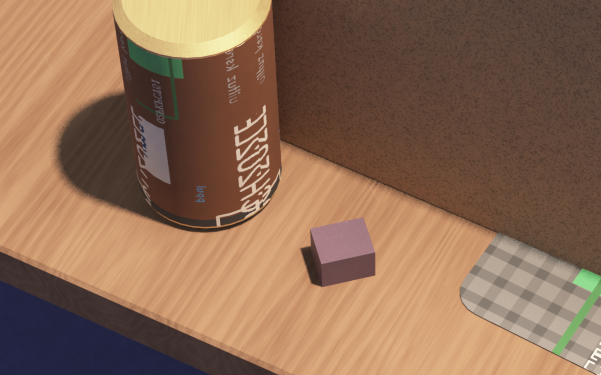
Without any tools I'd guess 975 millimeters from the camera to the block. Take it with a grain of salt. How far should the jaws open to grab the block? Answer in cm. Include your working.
Distance from the camera ~ 87.3 cm
Endpoints: (313, 258), (372, 245)
Span in the image = sqrt((372 - 313)**2 + (258 - 245)**2) = 60 px
Focal length ~ 2000 px
True span = distance from the camera * span in the image / focal length = 87.3 * 60 / 2000 = 2.6 cm
